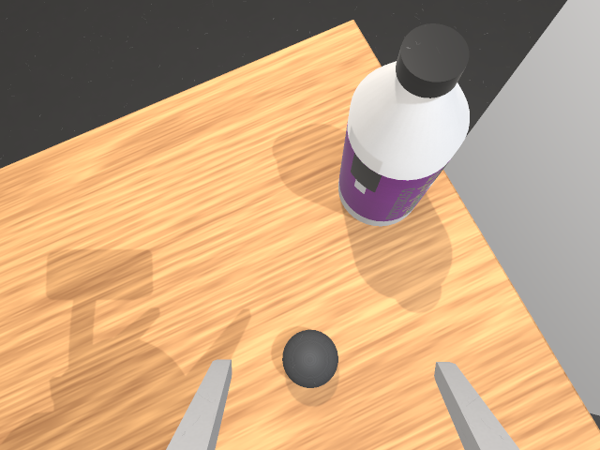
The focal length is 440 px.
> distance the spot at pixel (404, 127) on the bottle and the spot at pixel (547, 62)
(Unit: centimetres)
59.2 cm
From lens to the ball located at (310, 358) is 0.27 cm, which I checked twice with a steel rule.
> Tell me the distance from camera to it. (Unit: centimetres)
0.27 cm can't be right. It looks like about 29.1 cm.
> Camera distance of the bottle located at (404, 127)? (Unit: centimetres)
22 cm
